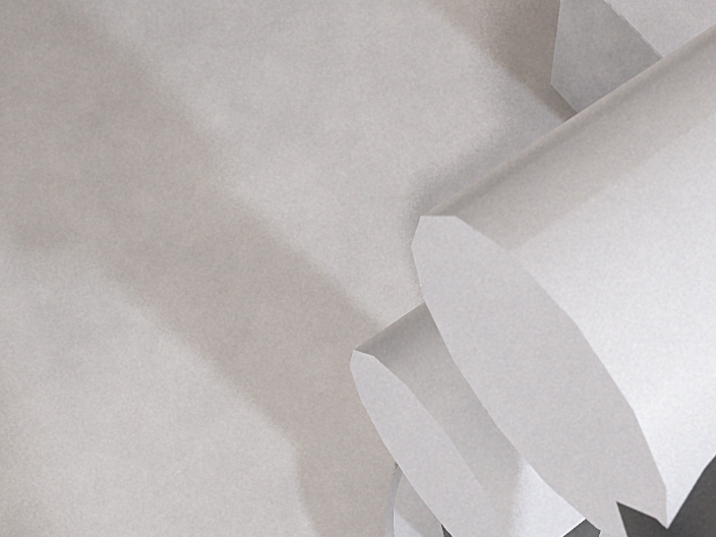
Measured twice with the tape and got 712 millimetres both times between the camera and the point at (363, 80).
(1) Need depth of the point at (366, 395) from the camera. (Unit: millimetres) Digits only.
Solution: 438
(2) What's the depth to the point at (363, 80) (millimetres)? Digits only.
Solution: 712
